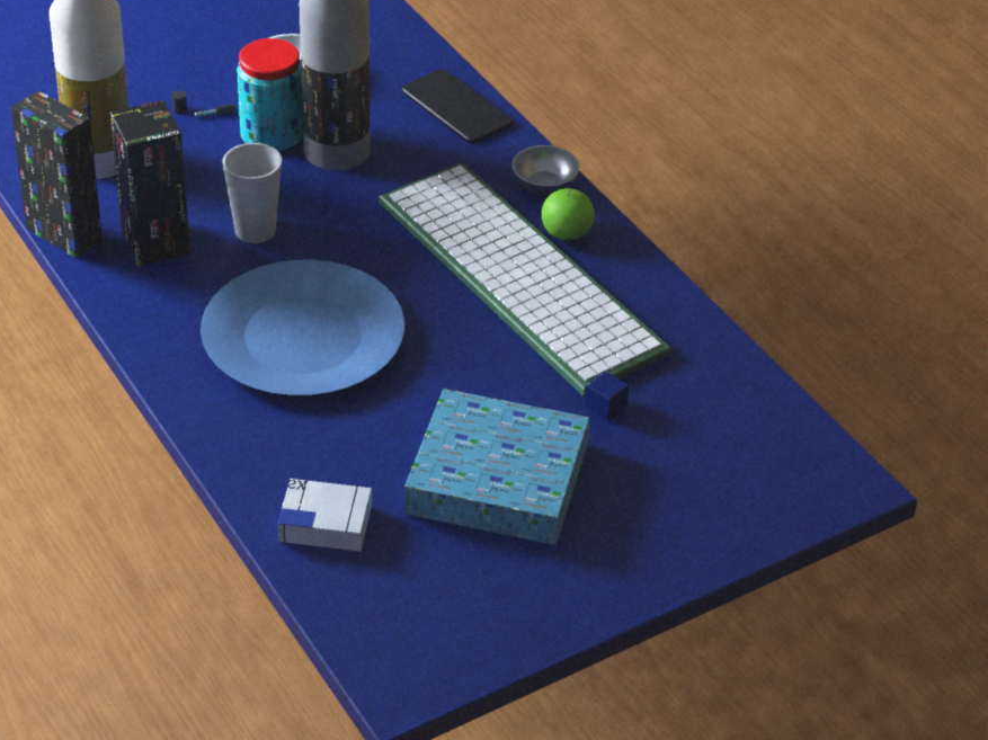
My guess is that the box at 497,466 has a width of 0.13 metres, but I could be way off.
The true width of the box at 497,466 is 0.18 metres.
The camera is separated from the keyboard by 2.79 metres.
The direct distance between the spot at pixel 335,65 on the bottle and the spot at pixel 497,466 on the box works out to 0.63 metres.
